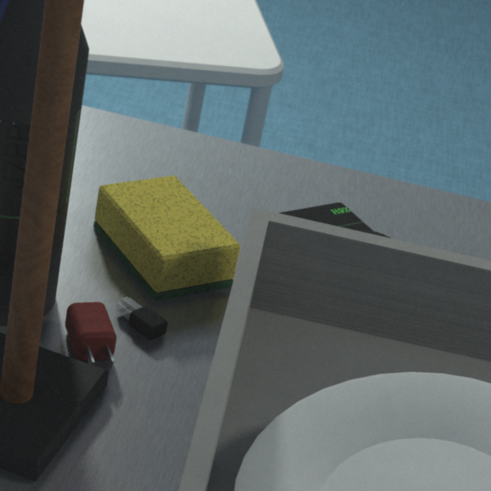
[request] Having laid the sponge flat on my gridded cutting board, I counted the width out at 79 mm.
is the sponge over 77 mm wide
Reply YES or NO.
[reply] YES
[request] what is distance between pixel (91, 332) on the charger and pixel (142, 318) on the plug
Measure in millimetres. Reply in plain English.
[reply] I get 56 mm.
